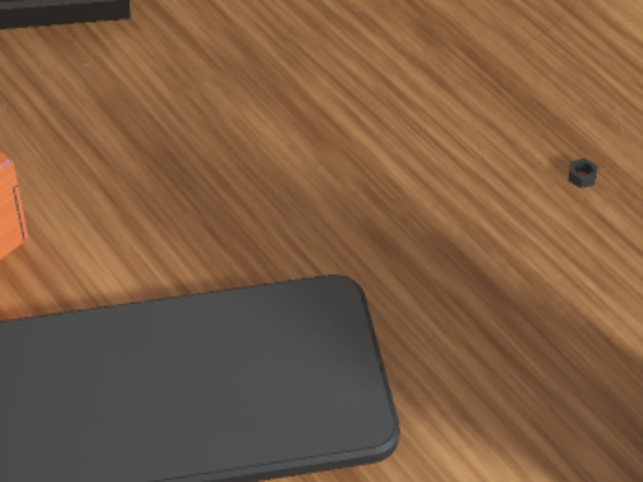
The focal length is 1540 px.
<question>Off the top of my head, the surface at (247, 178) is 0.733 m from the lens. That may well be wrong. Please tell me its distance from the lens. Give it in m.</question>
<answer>0.561 m</answer>
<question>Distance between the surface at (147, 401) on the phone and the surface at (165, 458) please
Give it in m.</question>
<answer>0.022 m</answer>
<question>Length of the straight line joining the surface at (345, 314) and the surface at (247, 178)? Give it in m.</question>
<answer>0.077 m</answer>
